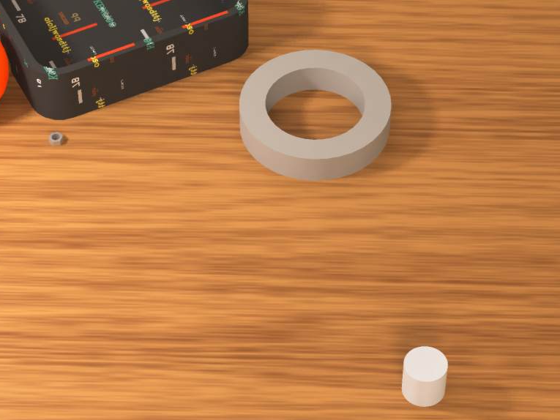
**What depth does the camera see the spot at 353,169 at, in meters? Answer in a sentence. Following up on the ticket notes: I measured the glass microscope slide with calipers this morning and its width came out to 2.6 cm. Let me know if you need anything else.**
The distance between the lens and the spot at 353,169 is 1.52 meters.

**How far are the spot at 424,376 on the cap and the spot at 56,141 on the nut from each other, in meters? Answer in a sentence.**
The 3D distance between the spot at 424,376 on the cap and the spot at 56,141 on the nut comes to 0.36 meters.

